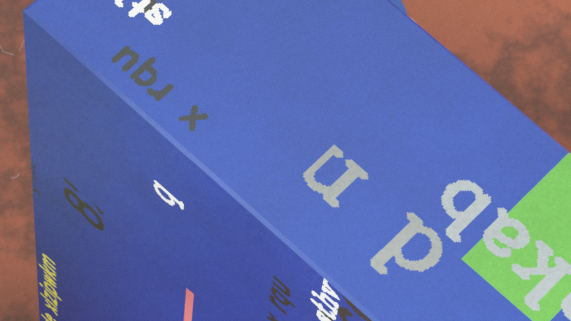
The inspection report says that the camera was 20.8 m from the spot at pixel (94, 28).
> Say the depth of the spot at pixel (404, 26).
About 21 inches
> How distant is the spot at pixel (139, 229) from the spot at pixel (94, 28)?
About 2.4 inches
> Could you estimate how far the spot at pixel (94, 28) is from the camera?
20.8 m can't be right. It looks like about 20.8 inches.
